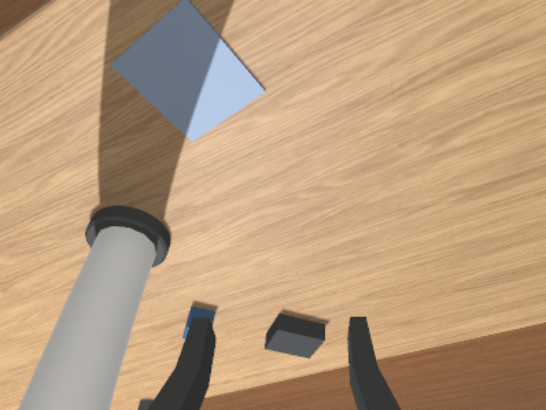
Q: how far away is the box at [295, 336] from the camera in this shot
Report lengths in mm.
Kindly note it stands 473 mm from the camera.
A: The box at [295, 336] has a depth from the camera of 473 mm.
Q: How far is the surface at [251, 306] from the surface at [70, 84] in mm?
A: Straight-line distance, the surface at [251, 306] to the surface at [70, 84]: 271 mm.
